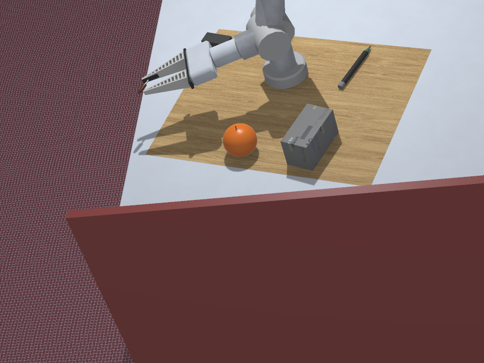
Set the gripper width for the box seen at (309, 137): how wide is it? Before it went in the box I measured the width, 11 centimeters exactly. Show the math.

True size ≈ 11.0 cm (as stated)
So the width is 11.0 cm.
